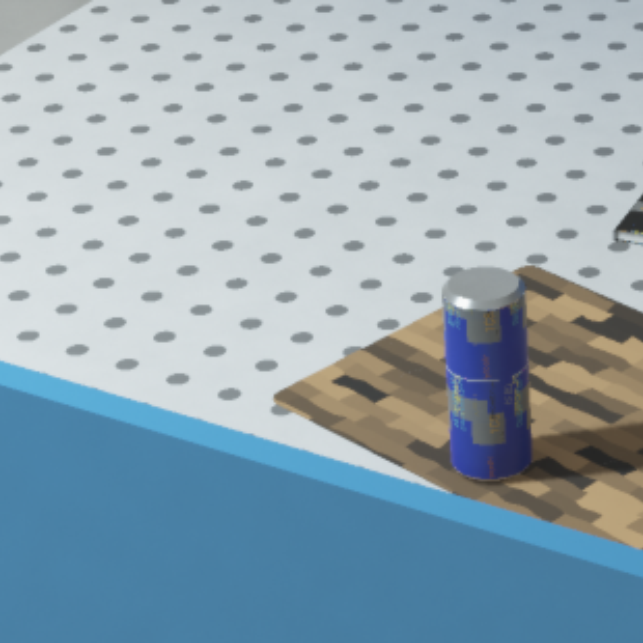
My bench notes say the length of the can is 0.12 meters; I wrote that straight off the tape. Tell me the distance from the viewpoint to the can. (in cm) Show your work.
True span ≈ 12.0 cm (as stated)
Edges: (482, 268), (491, 482)
Span in the image = √((491 − 482)² + (482 − 268)²) = 214 px
Focal length ≈ 3120 px
Distance = focal length × true span / span in the image = 3120 × 12.0 / 214 = 175.0 cm
